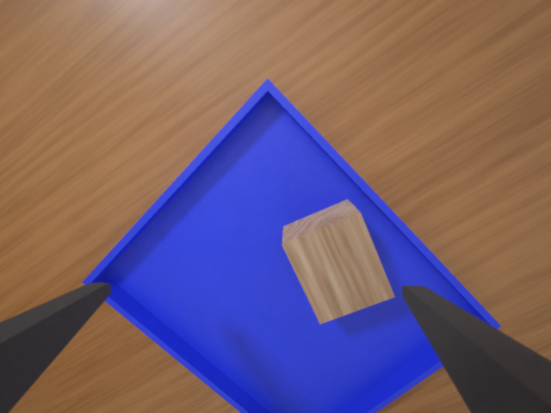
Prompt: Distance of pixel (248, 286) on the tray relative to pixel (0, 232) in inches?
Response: 5.8 inches.

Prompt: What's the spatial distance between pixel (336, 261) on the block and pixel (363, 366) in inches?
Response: 3.5 inches.

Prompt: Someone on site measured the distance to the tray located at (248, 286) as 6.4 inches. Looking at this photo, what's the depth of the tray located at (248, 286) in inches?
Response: 6.4 inches.

